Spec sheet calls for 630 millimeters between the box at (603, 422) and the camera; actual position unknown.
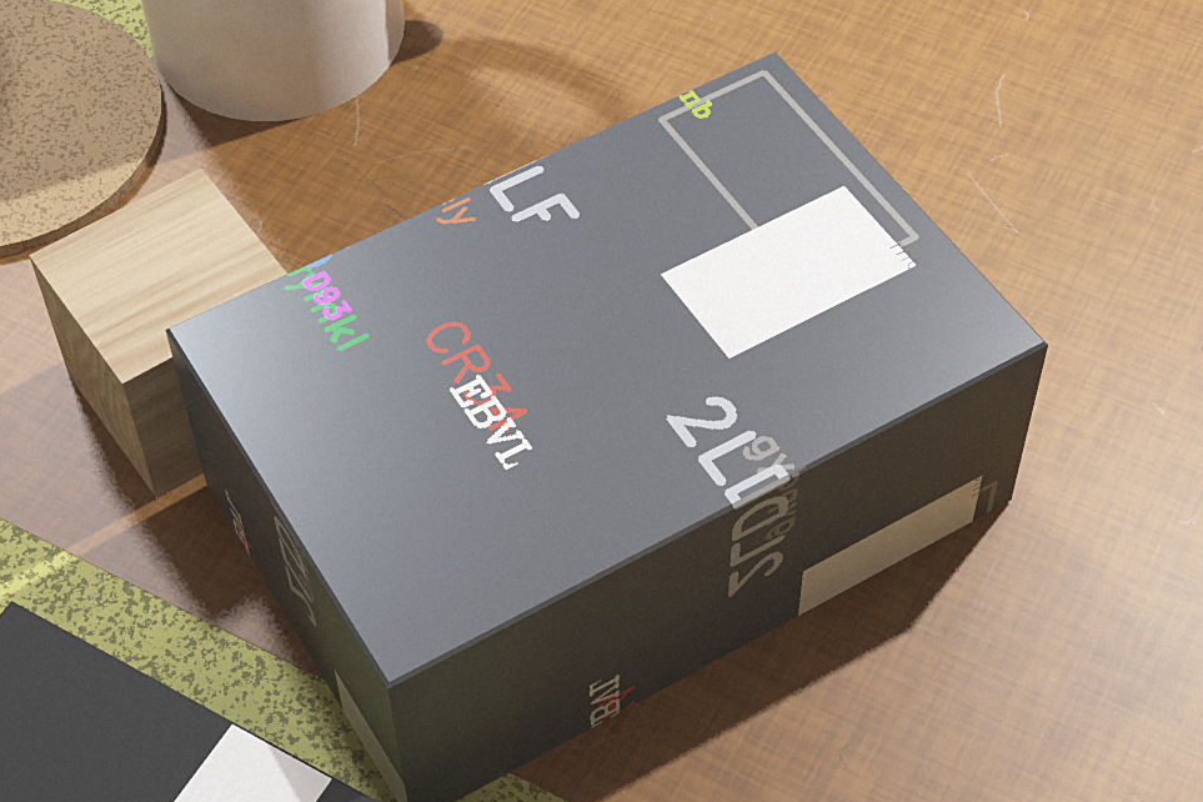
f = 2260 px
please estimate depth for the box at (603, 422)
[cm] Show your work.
True size: about 11.6 cm
Opposite edges: (498, 177), (750, 640)
Size in pixels = sqrt((750 - 498)^2 + (640 - 177)^2) = 527 px
Depth = focal length * true size / size in pixels = 2260 * 11.6 / 527 = 49.7 cm
